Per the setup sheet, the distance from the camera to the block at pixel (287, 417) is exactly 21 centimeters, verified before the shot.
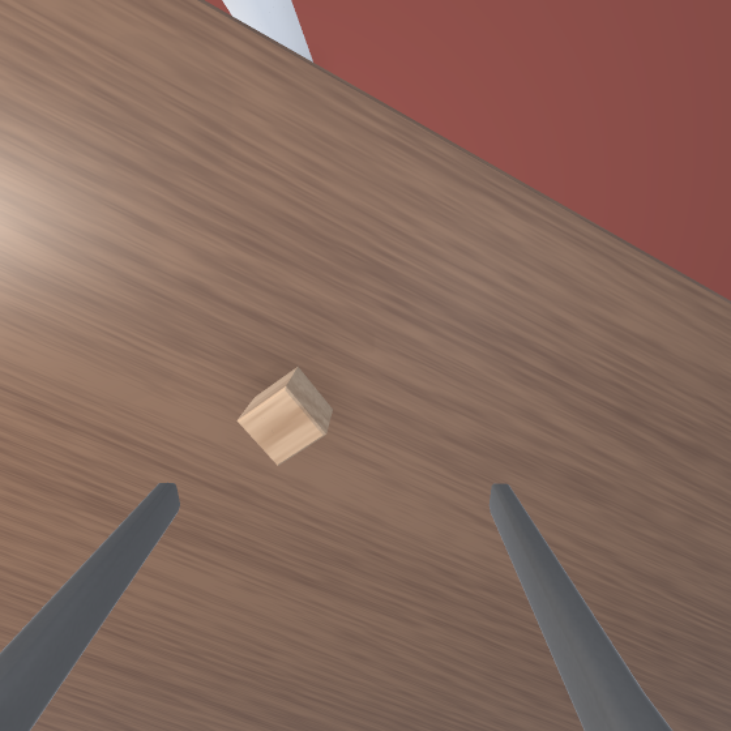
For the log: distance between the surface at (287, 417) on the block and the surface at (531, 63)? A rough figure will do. Approximately 106 centimeters
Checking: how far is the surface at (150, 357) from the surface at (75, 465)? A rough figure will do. Approximately 11 centimeters
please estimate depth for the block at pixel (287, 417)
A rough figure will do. 21 centimeters
